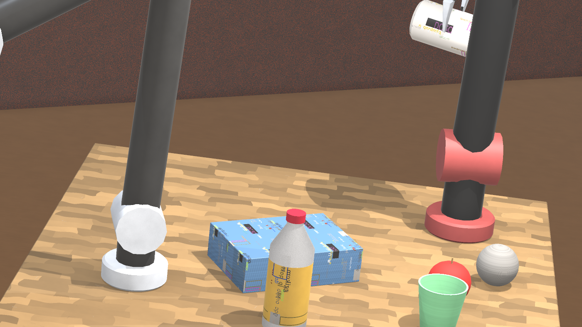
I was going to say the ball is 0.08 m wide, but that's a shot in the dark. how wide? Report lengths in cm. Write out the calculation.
Distance: about 300.6 cm
Edge pixels: (476, 265), (518, 265)
Size in the image = 518 - 476 = 42 px
Focal length: about 1780 px
Actual size = distance * size in the image / focal length = 300.6 * 42 / 1780 = 7.1 cm
